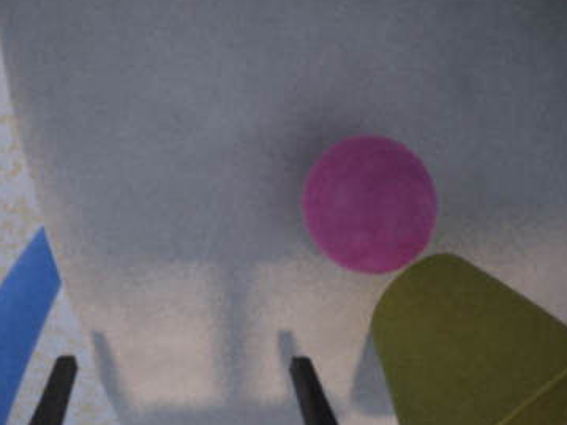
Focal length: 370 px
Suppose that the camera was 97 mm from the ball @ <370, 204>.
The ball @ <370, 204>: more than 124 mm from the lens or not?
nope
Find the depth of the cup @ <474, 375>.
100 mm from the camera.
